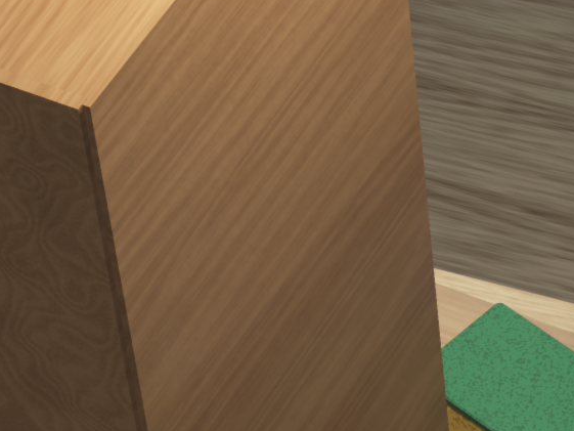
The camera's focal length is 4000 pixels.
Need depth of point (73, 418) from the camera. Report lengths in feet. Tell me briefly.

Depth: 5.9 ft.

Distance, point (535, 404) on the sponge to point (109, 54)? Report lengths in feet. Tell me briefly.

About 1.9 ft.

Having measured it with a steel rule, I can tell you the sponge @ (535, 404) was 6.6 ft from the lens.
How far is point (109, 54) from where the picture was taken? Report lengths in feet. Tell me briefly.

5 ft.

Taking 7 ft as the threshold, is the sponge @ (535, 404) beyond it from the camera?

No.

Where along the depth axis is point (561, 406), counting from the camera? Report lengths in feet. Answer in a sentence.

It's 6.6 ft away.

